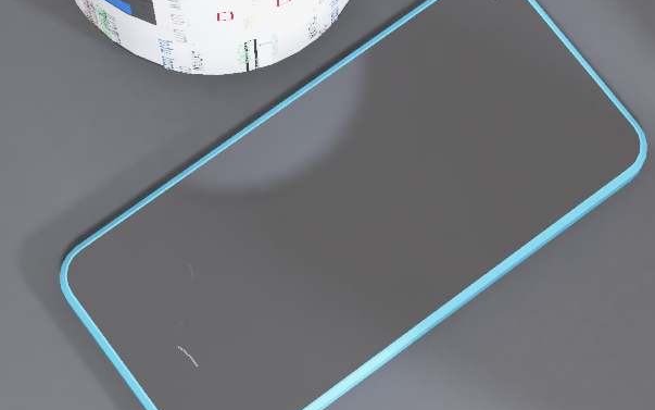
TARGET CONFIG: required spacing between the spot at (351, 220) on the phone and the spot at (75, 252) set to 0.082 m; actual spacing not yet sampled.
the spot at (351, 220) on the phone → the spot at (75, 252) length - 0.073 m
